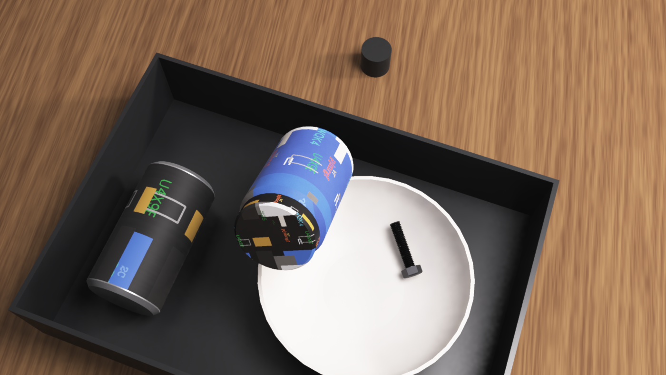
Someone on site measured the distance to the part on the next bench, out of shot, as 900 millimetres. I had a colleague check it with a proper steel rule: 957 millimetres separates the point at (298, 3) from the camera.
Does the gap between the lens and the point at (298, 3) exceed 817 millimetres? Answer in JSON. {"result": true}
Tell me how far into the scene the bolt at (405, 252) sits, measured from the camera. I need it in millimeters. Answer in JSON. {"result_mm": 774}
